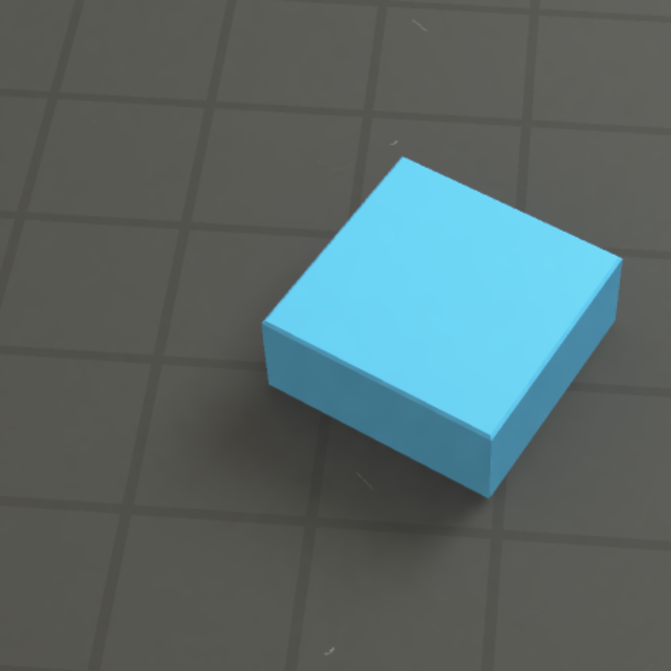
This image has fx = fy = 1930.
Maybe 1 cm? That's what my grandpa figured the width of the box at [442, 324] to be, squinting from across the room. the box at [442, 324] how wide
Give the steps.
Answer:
Depth ≈ 47.9 cm
Endpoints: (319, 256), (568, 385)
Size in the image = √((568 - 319)² + (385 - 256)²) = 280 px
Real size = depth × size in the image / focal length = 47.9 × 280 / 1930 = 6.9 cm
